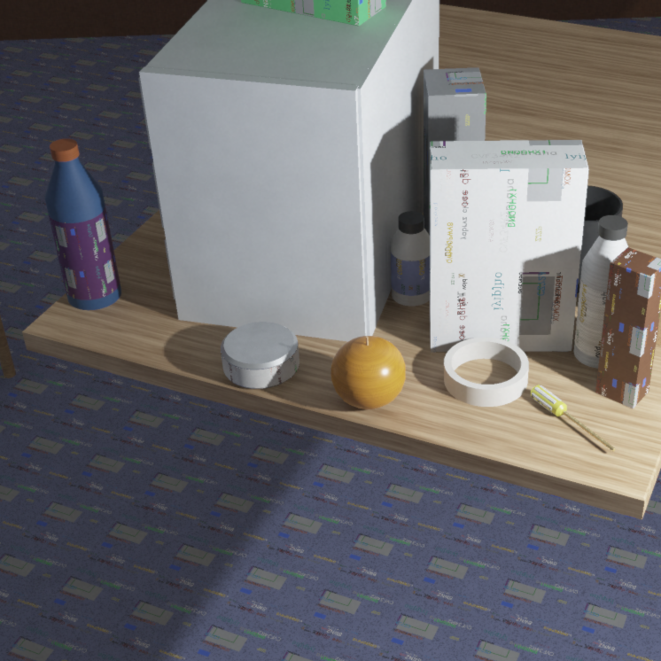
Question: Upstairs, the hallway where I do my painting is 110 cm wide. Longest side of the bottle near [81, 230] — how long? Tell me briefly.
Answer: Estimated 21 cm.

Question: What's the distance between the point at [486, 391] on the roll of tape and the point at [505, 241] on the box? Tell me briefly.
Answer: Around 16 cm, point to point.

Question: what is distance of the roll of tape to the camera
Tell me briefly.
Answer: Roughly 125 cm from the viewpoint.

